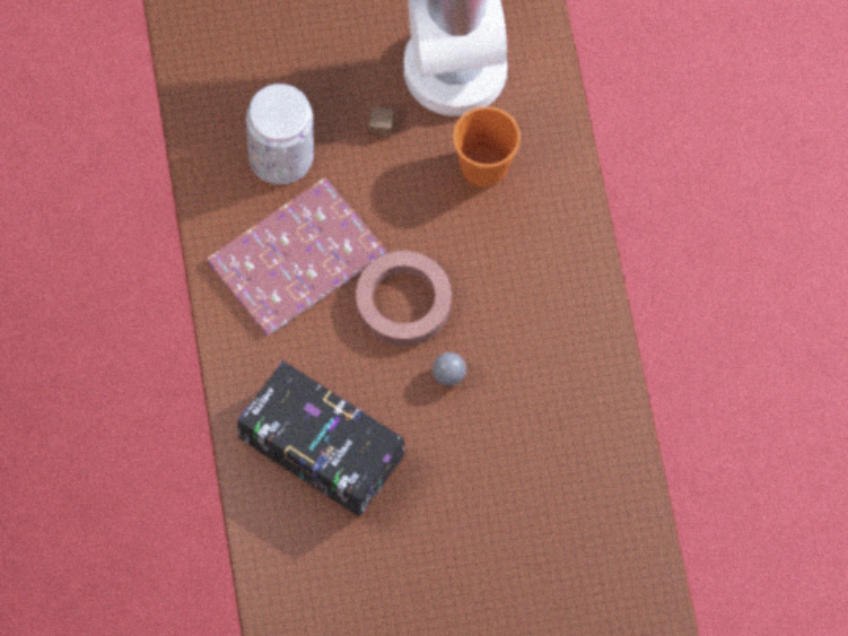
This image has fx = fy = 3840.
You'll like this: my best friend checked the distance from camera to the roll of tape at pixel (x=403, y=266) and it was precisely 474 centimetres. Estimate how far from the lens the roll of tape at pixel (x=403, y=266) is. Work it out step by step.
Depth = 474.0 cm (given)
No estimate is needed, so the answer is 474.0 cm.
